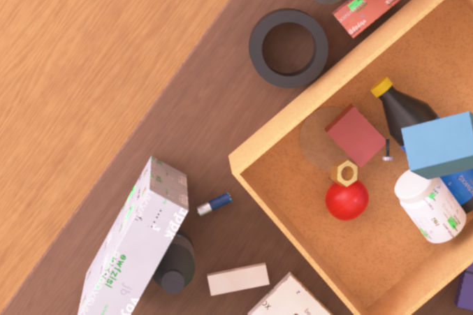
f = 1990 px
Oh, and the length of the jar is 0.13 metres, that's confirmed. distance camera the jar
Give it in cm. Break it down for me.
Actual size = 13.0 cm, as given
Opposite edges: (405, 171), (454, 237)
Size in pixels = √((454 - 405)² + (237 - 171)²) = 82 px
Depth = focal length × actual size / size in pixels = 1990 × 13.0 / 82 = 315.5 cm
